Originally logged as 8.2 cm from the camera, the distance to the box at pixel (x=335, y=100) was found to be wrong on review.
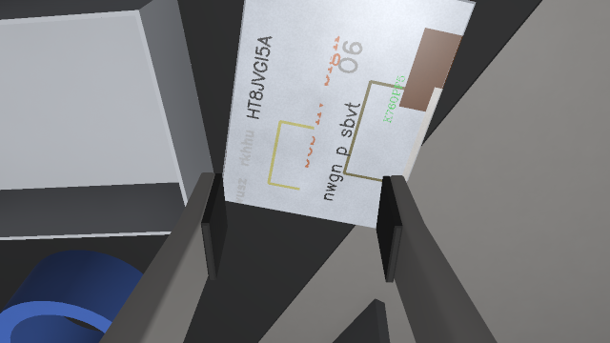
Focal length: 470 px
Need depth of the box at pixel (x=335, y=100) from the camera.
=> approx. 21.6 cm
